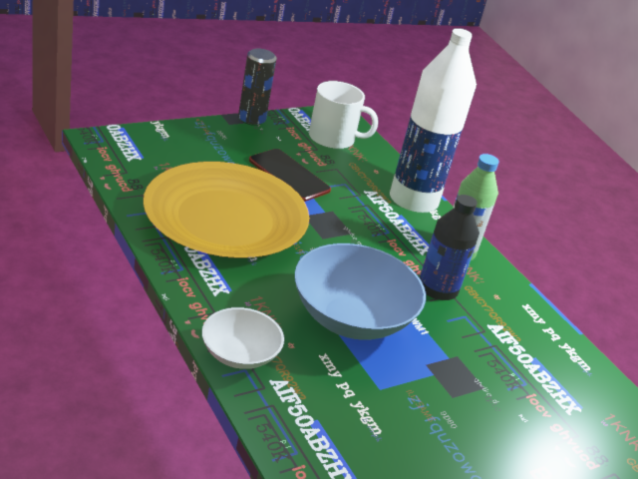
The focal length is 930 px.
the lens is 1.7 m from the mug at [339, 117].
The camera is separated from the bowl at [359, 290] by 1.39 m.
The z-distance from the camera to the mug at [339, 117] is 1.7 m.
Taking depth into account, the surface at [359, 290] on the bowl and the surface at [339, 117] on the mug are 0.43 m apart.
